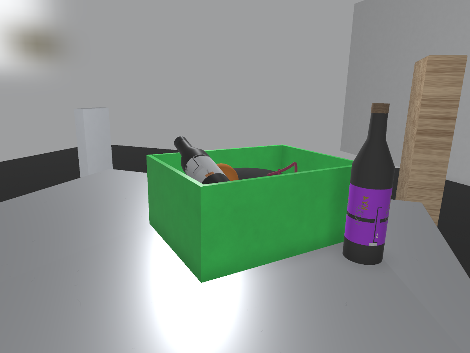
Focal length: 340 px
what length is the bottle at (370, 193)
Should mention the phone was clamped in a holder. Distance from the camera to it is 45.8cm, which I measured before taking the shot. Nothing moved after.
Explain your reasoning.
Distance from the camera ≈ 45.8 cm (as stated)
Endpoints: (362, 264), (380, 103)
Size in pixels = √((380 - 362)² + (264 - 103)²) = 162 px
Actual size = distance from the camera × size in pixels / focal length = 45.8 × 162 / 340 = 21.8 cm
